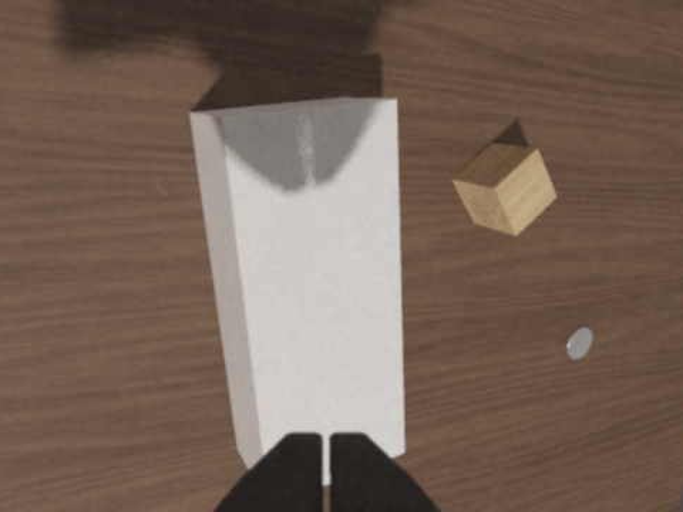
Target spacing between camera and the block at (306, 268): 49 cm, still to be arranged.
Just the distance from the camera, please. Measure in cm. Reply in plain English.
The camera is separated from the block at (306, 268) by 17.1 cm.

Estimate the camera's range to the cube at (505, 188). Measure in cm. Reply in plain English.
Along the camera's viewing axis, the cube at (505, 188) is 21.9 cm out.

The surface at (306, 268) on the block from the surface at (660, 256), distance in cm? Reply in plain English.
A straight line from the surface at (306, 268) on the block to the surface at (660, 256) would be 25.2 cm long.

